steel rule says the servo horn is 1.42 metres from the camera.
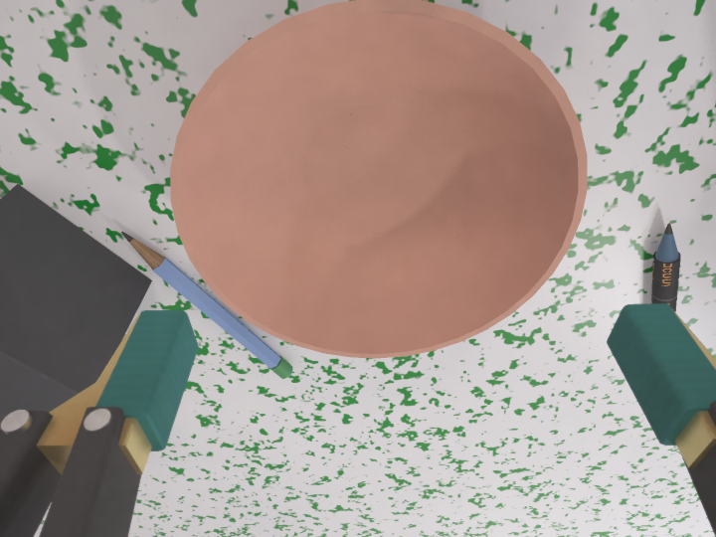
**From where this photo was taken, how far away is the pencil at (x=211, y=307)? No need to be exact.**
0.24 metres from the camera.

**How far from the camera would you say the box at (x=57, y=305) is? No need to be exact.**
The box at (x=57, y=305) sits about 0.19 metres away.

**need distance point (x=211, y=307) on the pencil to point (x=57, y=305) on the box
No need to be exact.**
Around 0.07 metres, point to point.

